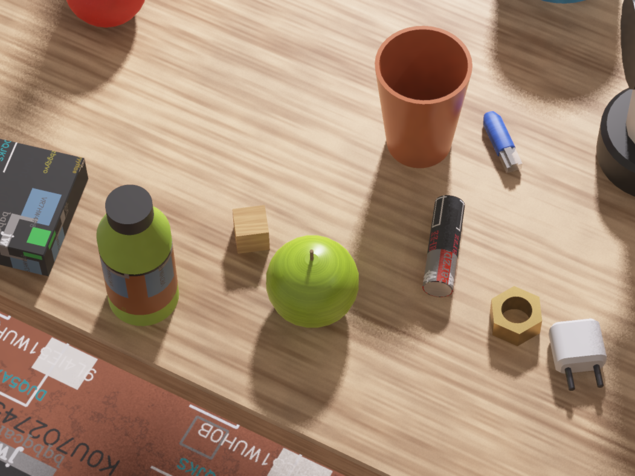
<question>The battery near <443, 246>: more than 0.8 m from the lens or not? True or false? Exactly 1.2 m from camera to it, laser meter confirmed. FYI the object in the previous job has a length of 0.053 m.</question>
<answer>True</answer>
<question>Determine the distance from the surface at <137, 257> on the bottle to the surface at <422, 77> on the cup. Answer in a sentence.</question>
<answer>A string stretched from the surface at <137, 257> on the bottle to the surface at <422, 77> on the cup would measure 0.23 m.</answer>
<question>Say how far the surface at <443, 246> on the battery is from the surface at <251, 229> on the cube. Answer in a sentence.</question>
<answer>The distance from the surface at <443, 246> on the battery to the surface at <251, 229> on the cube is 0.12 m.</answer>
